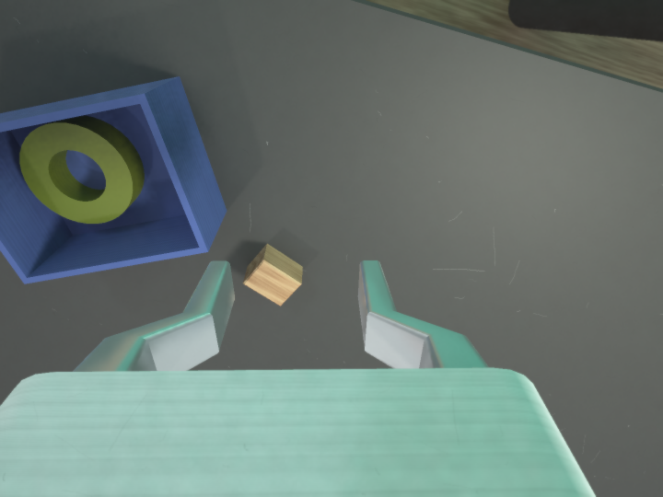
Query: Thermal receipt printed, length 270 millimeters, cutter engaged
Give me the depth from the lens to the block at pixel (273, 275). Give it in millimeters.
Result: 276
